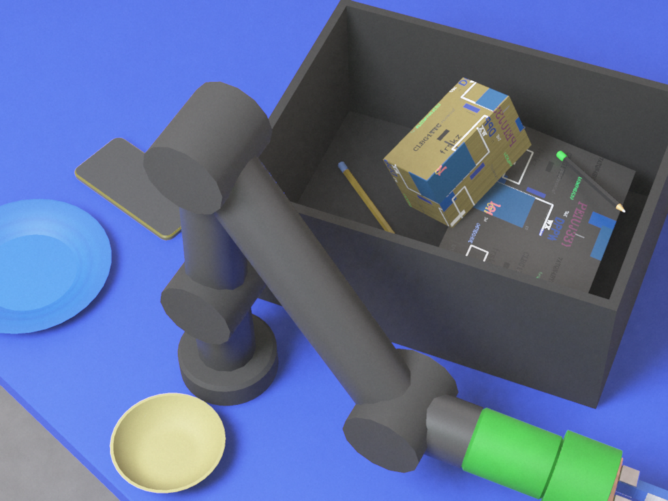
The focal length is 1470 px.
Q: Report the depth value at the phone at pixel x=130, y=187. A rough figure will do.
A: 1.7 m
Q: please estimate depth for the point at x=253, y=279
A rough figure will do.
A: 1.4 m
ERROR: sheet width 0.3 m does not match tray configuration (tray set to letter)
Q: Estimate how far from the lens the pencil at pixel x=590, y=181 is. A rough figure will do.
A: 1.6 m
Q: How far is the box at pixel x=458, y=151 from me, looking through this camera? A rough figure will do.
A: 1.5 m
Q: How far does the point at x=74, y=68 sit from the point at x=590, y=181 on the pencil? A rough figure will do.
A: 0.7 m
